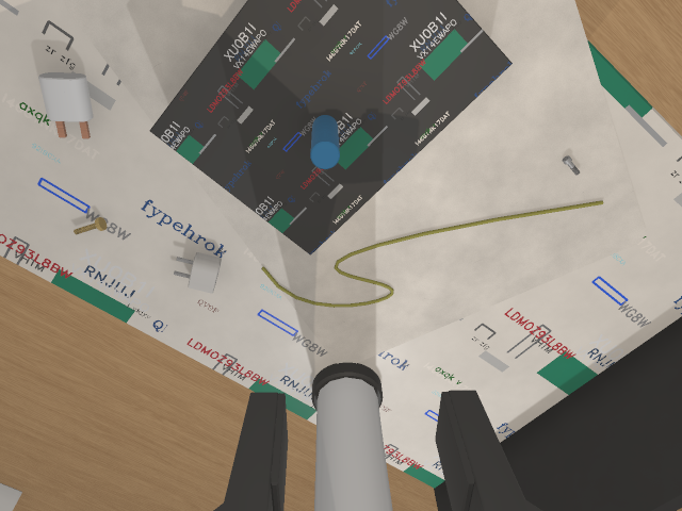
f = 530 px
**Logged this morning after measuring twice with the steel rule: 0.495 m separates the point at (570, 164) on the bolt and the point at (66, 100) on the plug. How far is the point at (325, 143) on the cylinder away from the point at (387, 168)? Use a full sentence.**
As the crow flies, the point at (325, 143) on the cylinder to the point at (387, 168) is 0.1 m.

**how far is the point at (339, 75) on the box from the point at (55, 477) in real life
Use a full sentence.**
The point at (339, 75) on the box and the point at (55, 477) are 2.201 m apart.

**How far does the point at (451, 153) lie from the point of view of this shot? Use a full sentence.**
The point at (451, 153) has a depth from the camera of 0.542 m.

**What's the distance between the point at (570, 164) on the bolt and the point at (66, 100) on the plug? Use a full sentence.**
Going straight from the point at (570, 164) on the bolt to the point at (66, 100) on the plug covers 0.495 m.

